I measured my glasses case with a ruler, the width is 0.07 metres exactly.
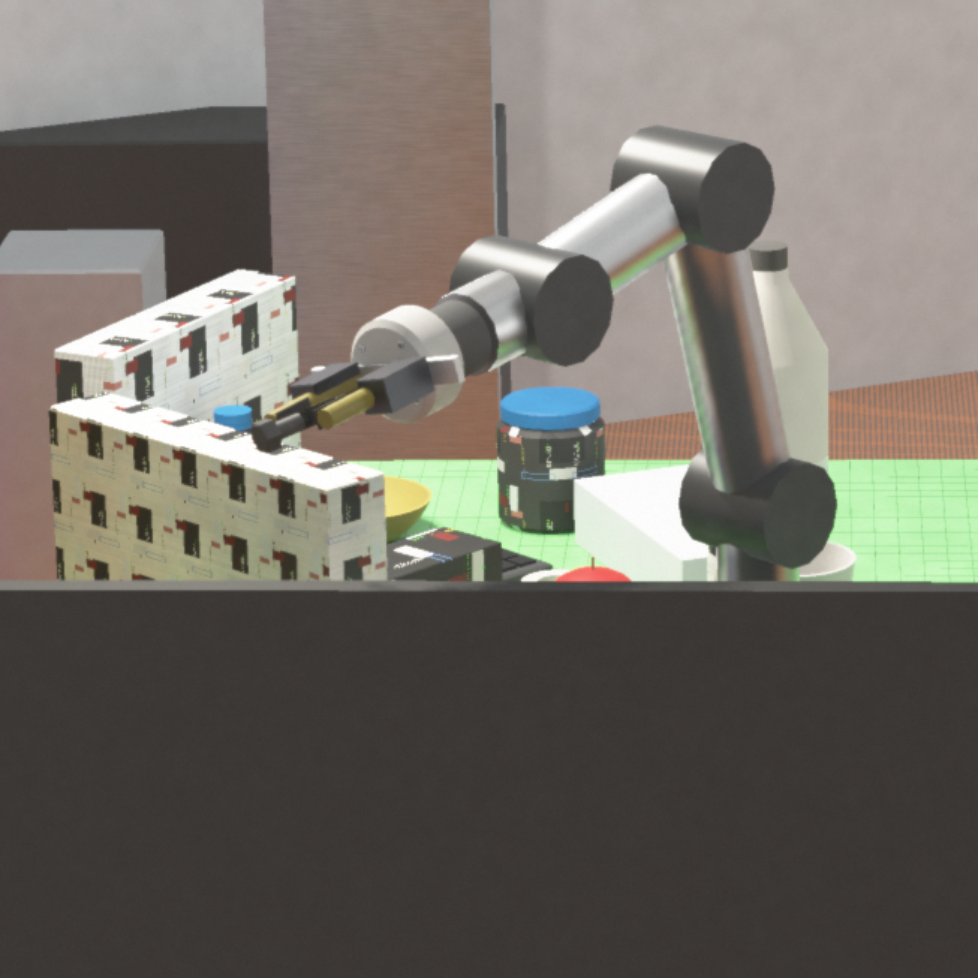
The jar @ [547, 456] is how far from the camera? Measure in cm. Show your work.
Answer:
True span ≈ 8.5 cm
Edge pixels: (497, 460), (604, 460)
Apparent span = 604 - 497 = 107 px
Focal length ≈ 4780 px
Distance from the camera = focal length * true span / apparent span = 4780 * 8.5 / 107 = 379.7 cm
